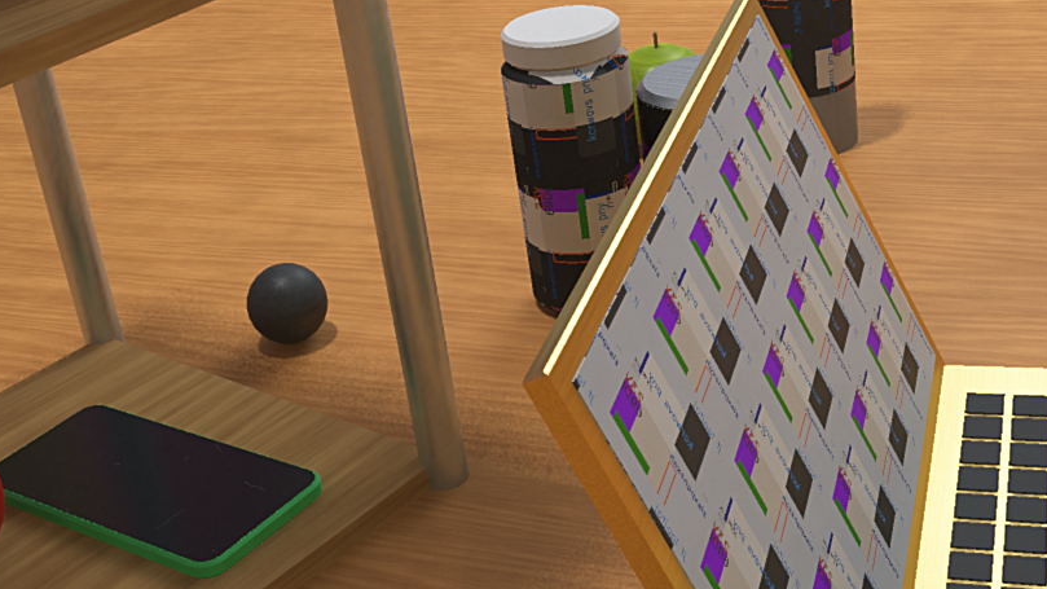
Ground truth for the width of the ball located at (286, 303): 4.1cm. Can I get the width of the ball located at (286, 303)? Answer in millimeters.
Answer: 41 millimetres
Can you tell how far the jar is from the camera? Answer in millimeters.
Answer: ~789 millimetres
